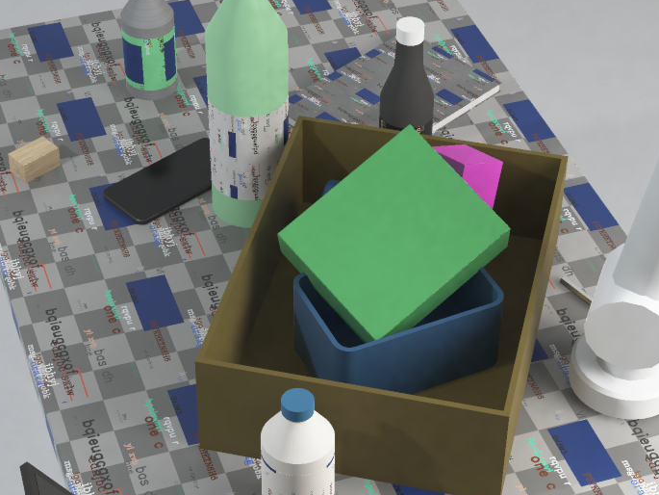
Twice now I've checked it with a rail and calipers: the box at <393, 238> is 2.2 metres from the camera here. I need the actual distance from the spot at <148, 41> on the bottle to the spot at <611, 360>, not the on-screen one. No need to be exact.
Approximately 0.9 metres.
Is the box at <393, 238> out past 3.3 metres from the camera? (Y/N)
N.
